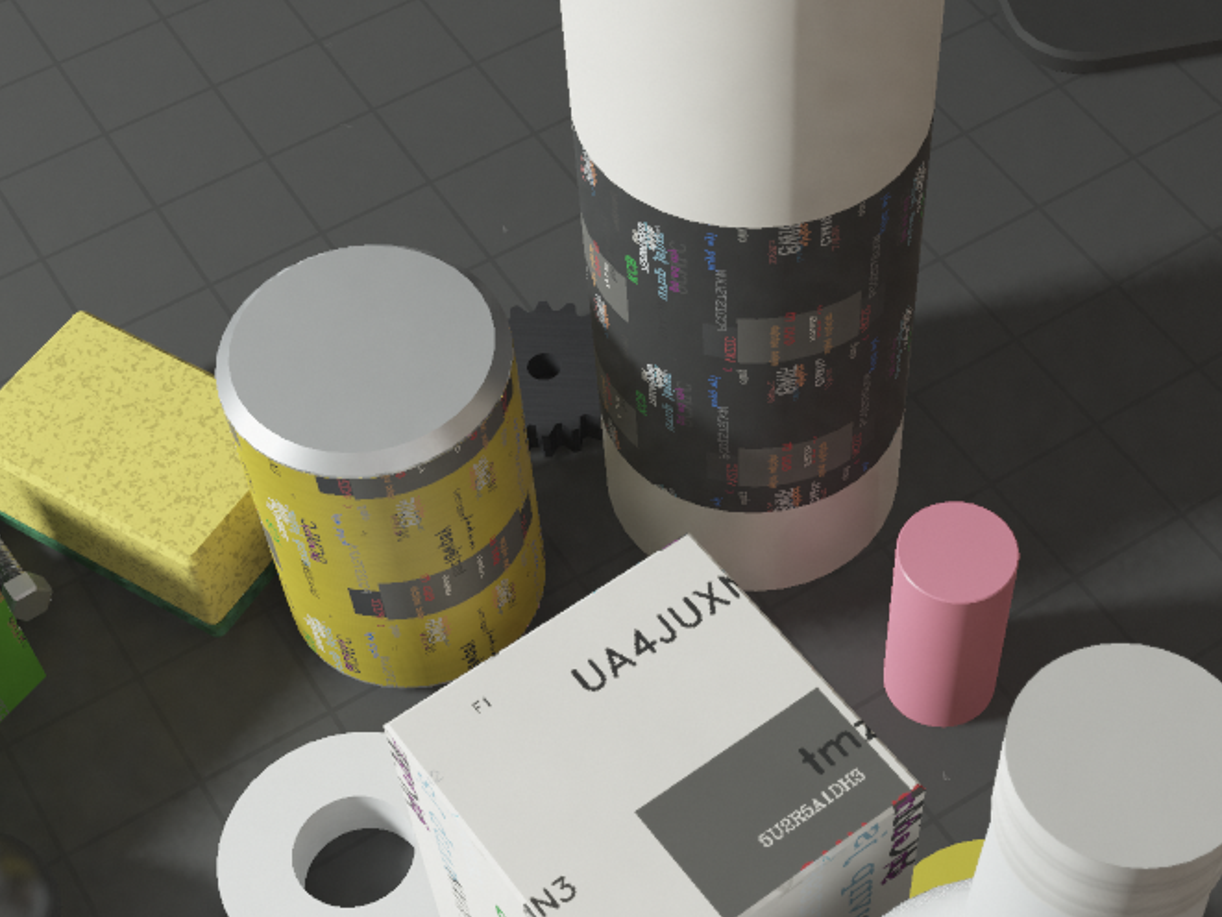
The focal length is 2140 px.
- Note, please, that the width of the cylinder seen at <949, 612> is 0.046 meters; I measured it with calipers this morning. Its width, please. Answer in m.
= 0.046
